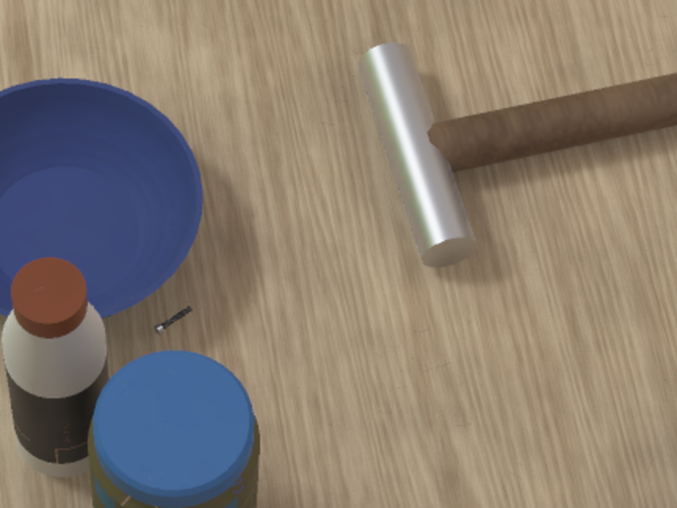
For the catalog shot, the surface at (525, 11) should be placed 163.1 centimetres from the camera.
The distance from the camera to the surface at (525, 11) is 122.3 centimetres.
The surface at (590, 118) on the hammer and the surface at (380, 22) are 12.1 centimetres apart.
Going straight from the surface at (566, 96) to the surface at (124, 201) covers 21.6 centimetres.
